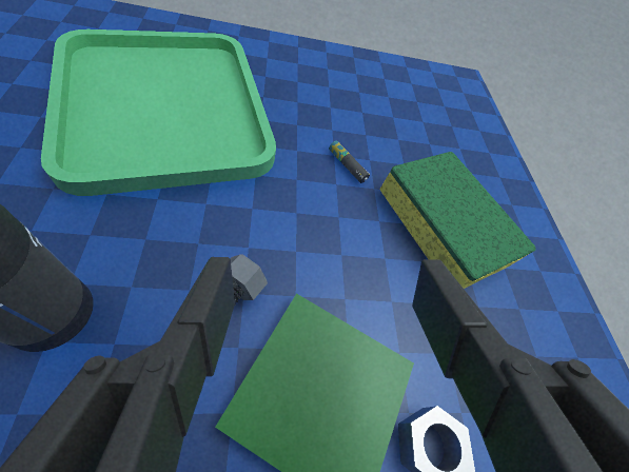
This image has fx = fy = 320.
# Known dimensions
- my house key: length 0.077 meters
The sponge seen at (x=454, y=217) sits 0.235 meters from the camera.
